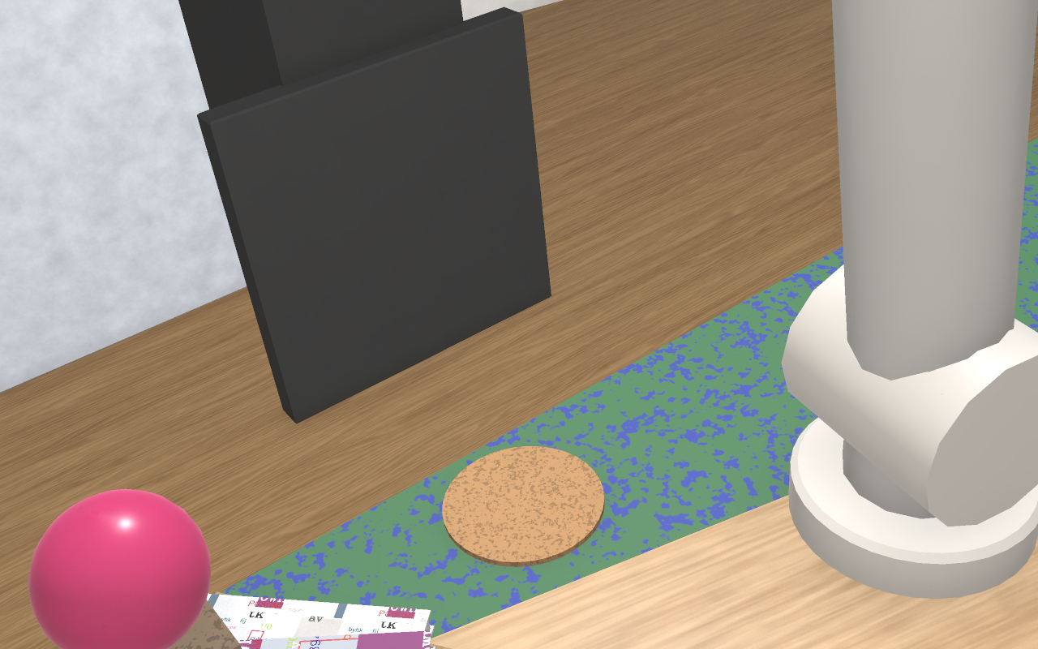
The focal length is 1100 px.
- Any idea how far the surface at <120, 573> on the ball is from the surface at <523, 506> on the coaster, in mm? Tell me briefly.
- approx 318 mm
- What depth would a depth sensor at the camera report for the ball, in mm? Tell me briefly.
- It's 396 mm away.
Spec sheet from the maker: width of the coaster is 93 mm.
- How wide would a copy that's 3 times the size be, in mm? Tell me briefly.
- Going by the figure you gave, it's 279 mm.
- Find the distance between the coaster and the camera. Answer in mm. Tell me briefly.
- That's 630 mm.
